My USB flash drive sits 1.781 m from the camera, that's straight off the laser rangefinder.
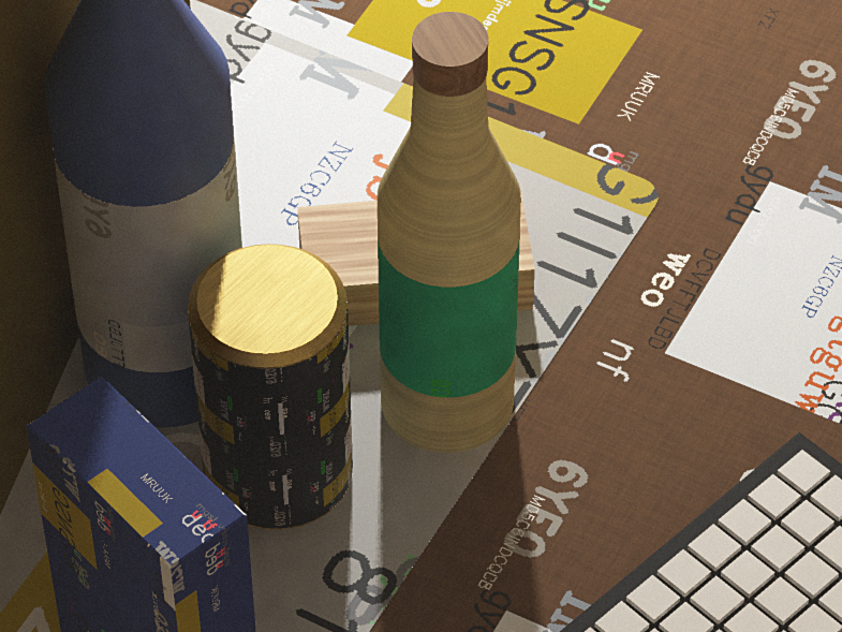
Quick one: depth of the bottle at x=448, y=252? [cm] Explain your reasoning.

Physical size ≈ 5.9 cm
Endpoints: (378, 232), (519, 232)
Size in pixels = 519 − 378 = 141 px
Focal length ≈ 3080 px
Depth = focal length × physical size ÷ size in pixels = 3080 × 5.9 ÷ 141 = 128.9 cm
